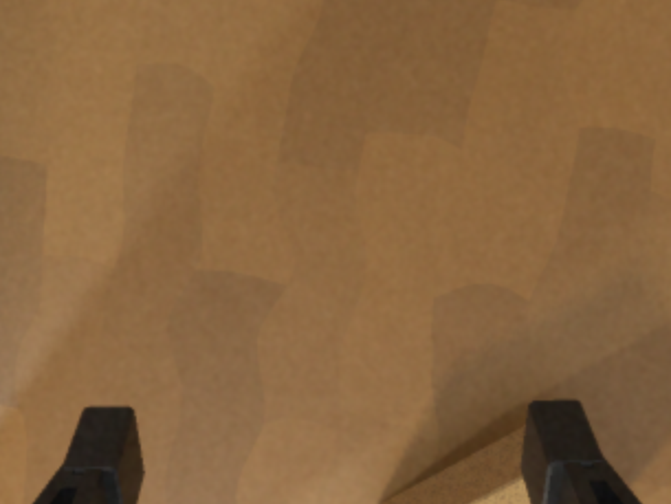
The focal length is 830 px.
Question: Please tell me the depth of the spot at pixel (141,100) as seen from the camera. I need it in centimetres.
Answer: I'd say 27.5 centimetres.

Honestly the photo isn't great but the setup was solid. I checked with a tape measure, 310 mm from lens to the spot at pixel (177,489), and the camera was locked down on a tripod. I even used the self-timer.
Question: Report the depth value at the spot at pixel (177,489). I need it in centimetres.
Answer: The depth is 31 centimetres.

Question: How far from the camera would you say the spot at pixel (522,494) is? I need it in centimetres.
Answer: 26.2 centimetres from the camera.

